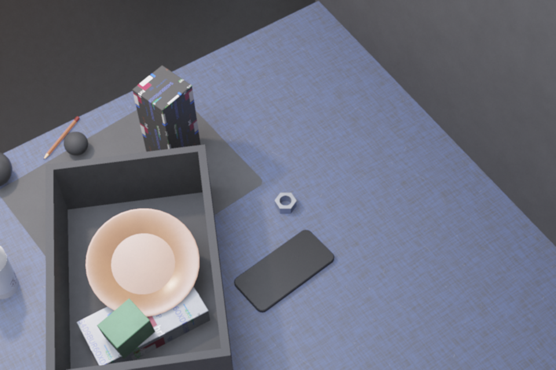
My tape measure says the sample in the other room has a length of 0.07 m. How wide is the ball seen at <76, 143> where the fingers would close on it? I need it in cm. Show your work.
Distance from the camera ≈ 170.8 cm
Endpoints: (63, 143), (87, 143)
Size in the image = 87 - 63 = 24 px
Focal length ≈ 970 px
True size = distance from the camera × size in the image / focal length = 170.8 × 24 / 970 = 4.2 cm
